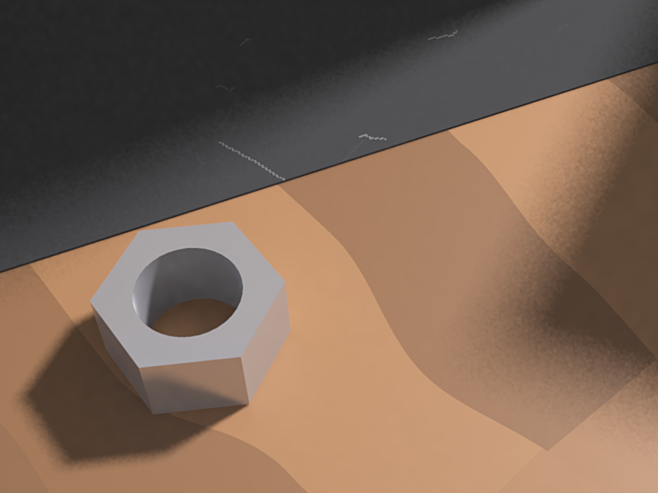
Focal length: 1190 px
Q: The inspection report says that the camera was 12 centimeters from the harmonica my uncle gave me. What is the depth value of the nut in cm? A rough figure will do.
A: I'd say 24 centimeters.
